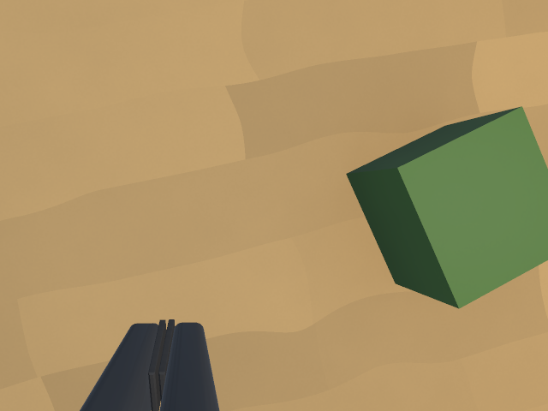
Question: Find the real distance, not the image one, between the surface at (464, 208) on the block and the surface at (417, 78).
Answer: 6.6 cm.

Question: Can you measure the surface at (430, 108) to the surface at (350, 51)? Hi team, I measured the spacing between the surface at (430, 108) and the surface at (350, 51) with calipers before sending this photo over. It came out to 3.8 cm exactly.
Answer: 3.8 cm.

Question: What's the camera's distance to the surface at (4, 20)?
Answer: 17.4 cm.

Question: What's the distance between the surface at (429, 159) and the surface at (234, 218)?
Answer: 7.2 cm.

